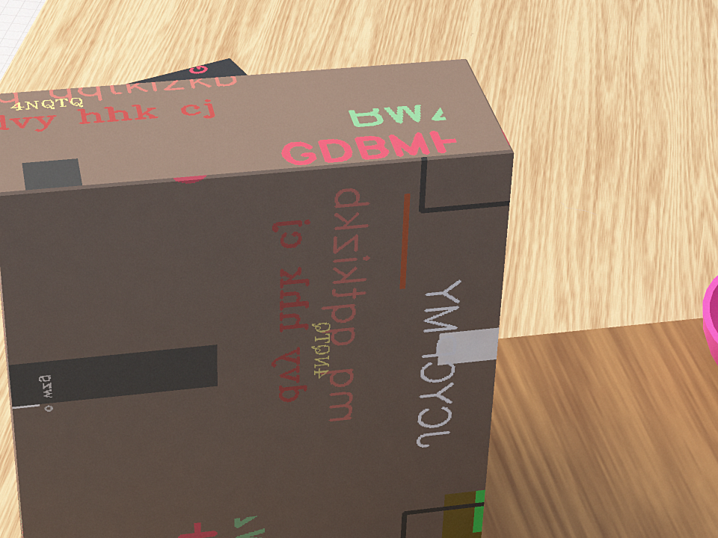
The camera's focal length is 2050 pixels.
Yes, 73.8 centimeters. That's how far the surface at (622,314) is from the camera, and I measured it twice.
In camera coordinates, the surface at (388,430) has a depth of 55.8 centimeters.
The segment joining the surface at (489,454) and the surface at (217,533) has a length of 13.3 centimeters.
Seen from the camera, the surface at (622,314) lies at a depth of 73.8 centimeters.
